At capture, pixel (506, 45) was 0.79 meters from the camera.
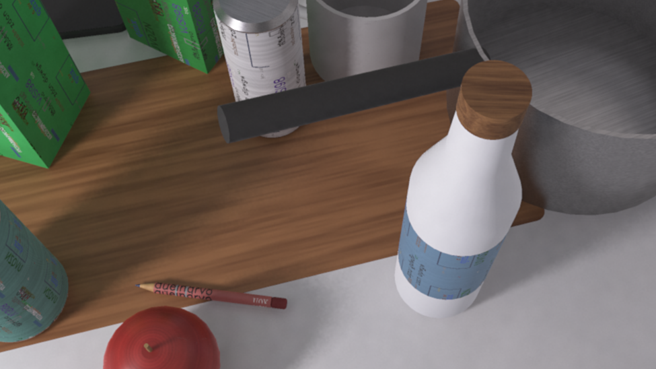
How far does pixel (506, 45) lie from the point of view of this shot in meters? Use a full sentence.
The range from the camera to pixel (506, 45) is 0.79 meters.
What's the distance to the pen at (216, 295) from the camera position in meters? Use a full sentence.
In camera coordinates, the pen at (216, 295) has a depth of 0.667 meters.
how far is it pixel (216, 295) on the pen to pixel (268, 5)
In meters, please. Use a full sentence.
In the real scene, pixel (216, 295) on the pen and pixel (268, 5) are separated by 0.257 meters, point to point.
